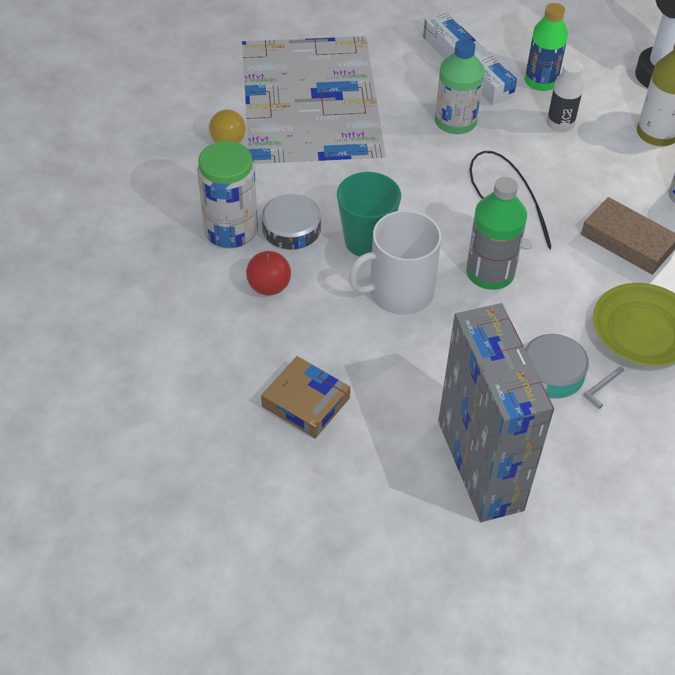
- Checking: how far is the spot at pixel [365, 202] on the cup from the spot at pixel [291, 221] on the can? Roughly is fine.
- 0.1 m.
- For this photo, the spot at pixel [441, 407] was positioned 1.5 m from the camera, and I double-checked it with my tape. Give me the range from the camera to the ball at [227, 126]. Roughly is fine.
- 1.8 m.
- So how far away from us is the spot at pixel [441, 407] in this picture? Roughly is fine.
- 1.5 m.
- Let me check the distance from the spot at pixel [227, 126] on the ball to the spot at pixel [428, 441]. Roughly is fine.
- 0.6 m.
